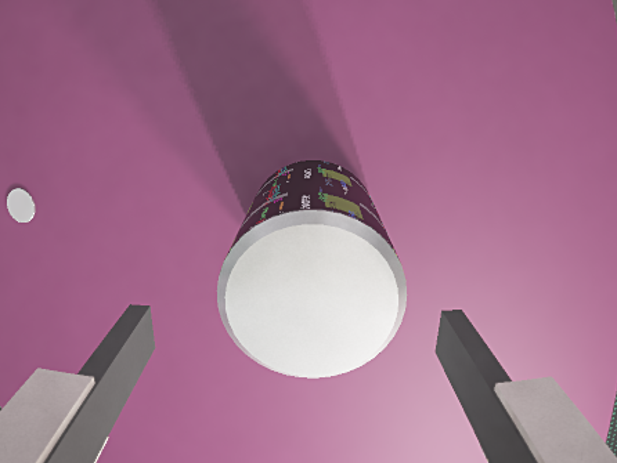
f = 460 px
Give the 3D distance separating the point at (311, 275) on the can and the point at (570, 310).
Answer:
About 0.236 m.
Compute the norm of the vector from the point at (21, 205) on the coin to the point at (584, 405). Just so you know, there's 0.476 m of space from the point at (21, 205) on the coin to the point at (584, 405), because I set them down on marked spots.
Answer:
0.476 m.
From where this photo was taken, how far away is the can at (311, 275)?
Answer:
About 0.168 m.
